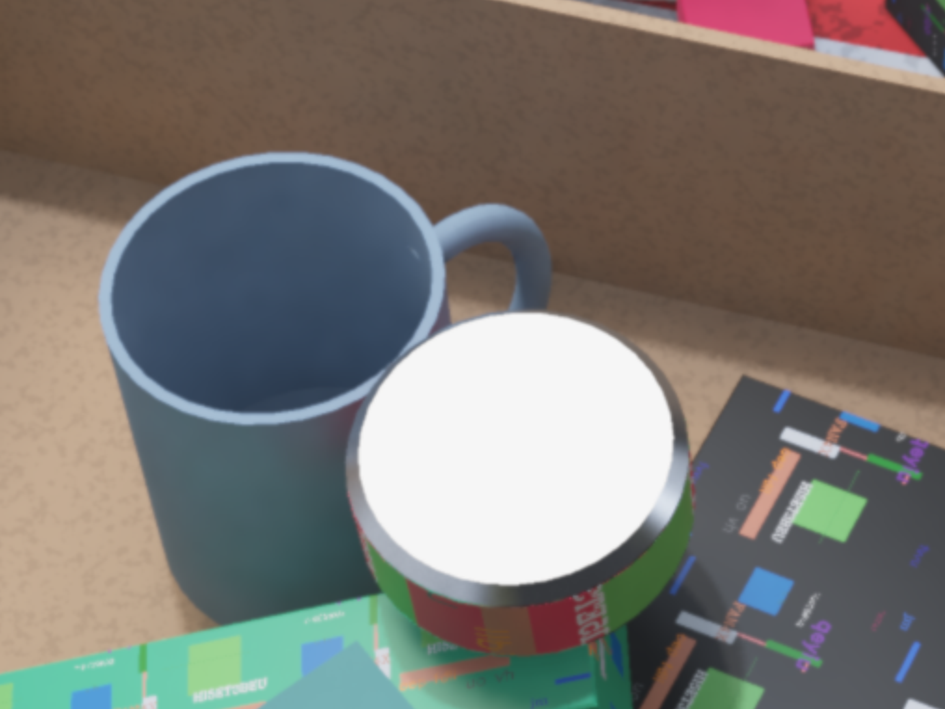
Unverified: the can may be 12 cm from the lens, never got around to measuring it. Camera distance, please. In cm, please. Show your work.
Real size ≈ 8.4 cm
Edges: (352, 507), (691, 459)
Size in the image = √((691 − 352)² + (507 − 459)²) = 342 px
Focal length ≈ 3490 px
Depth = focal length × real size / size in the image = 3490 × 8.4 / 342 = 85.7 cm
